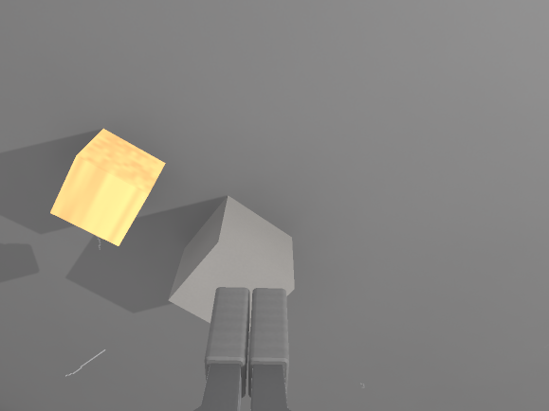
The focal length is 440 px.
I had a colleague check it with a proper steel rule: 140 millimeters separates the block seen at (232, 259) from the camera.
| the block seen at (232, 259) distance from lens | 140 millimeters |
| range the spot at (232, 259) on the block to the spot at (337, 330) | 82 millimeters |
